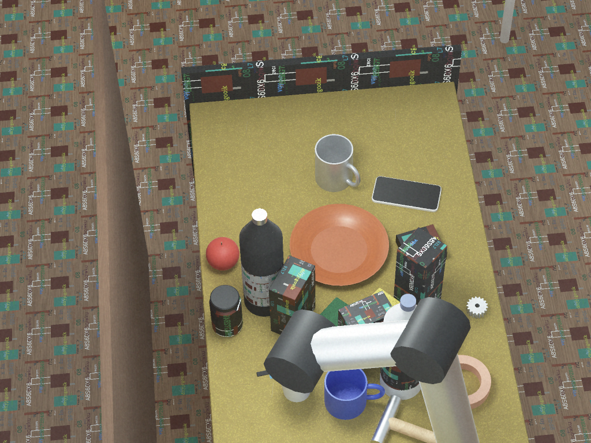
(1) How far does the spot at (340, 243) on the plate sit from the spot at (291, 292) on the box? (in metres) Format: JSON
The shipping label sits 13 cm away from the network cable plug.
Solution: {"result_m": 0.3}
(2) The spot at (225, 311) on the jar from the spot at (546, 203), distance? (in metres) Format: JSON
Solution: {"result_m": 1.38}
